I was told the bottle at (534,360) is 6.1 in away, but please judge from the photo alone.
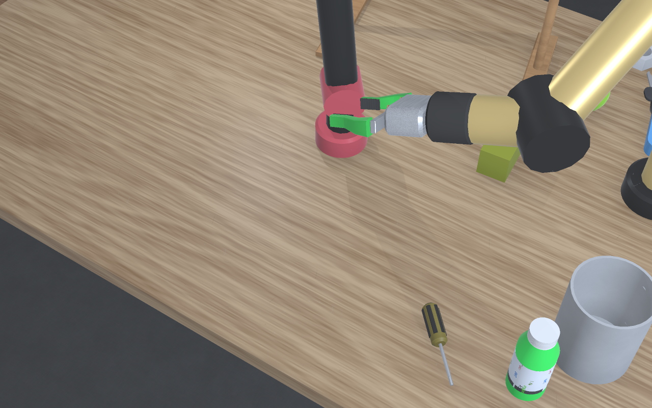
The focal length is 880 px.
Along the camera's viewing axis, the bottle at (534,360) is 34.9 in out.
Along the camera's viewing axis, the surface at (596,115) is 48.3 in out.
